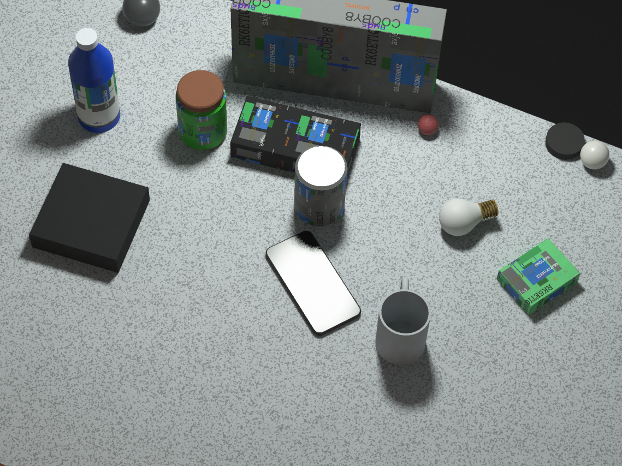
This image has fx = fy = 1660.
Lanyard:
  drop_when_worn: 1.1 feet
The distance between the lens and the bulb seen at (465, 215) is 7.8 feet.
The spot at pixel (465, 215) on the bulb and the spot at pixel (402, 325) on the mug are 0.6 feet apart.
